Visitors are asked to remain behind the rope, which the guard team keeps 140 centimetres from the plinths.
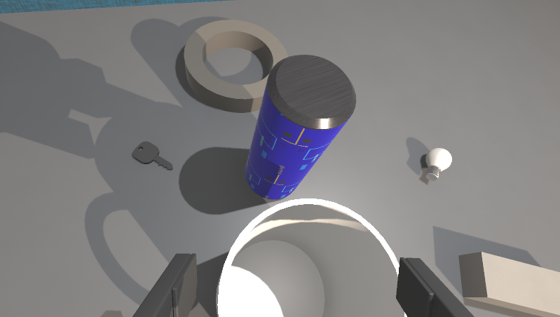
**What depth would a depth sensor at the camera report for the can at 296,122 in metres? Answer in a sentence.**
The can at 296,122 sits 0.15 m from the camera.

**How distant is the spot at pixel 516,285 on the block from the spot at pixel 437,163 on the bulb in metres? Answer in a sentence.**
The spot at pixel 437,163 on the bulb and the spot at pixel 516,285 on the block are 0.124 m apart.

